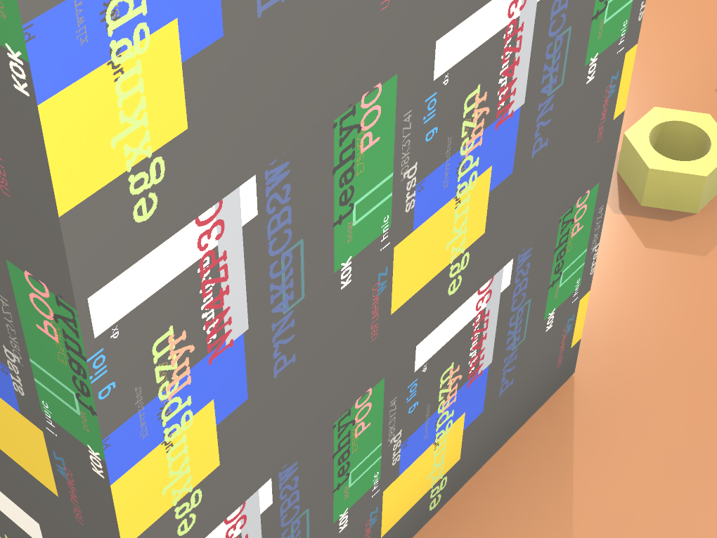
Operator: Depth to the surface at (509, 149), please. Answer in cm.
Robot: 37
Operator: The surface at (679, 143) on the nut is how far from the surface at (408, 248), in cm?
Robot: 27
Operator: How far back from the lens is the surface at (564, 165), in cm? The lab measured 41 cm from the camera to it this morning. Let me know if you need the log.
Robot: 41
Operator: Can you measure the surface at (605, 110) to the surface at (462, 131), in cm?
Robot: 8
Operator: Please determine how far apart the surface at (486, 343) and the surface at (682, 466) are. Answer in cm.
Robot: 10
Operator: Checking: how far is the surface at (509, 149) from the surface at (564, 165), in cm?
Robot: 4
